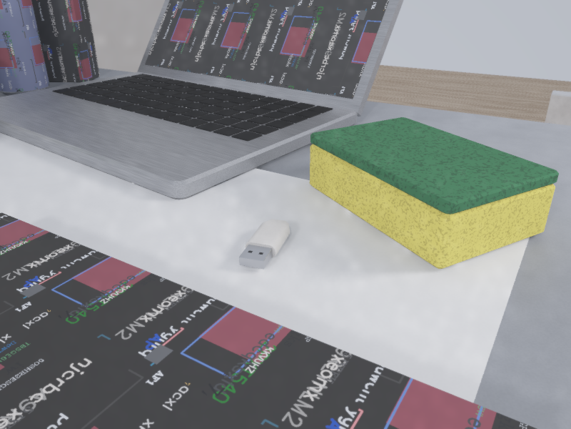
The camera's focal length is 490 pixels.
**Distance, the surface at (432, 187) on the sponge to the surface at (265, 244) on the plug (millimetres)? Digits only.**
80

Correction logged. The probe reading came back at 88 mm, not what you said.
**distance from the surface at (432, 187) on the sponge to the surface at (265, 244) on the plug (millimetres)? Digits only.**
88

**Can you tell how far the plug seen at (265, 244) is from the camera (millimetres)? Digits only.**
253

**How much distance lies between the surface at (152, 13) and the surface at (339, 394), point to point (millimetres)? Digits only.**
3988

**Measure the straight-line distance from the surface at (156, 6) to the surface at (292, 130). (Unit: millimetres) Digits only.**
3741

